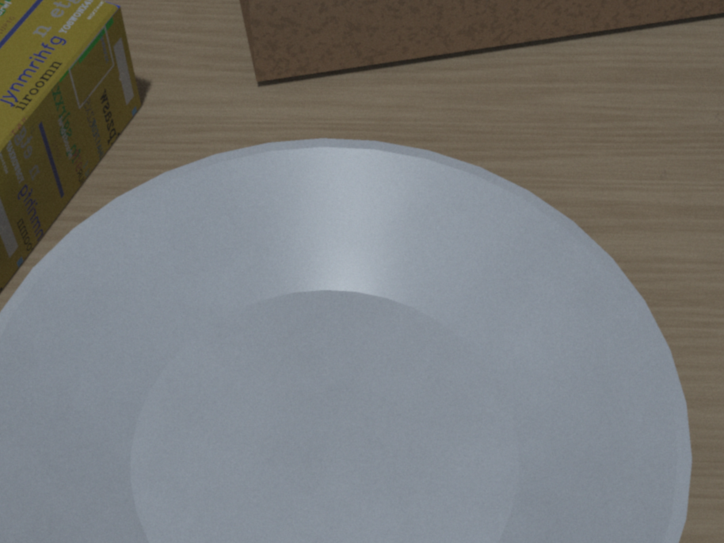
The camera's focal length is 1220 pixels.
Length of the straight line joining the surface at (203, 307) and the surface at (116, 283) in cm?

Around 2.3 centimeters.

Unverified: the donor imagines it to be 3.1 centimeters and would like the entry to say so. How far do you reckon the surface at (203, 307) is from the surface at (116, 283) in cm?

Around 2.3 centimeters.

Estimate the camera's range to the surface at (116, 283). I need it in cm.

Around 30.1 centimeters.

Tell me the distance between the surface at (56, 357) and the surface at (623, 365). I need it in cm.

Around 13.2 centimeters.

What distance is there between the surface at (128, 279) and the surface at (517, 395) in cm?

Around 9.9 centimeters.

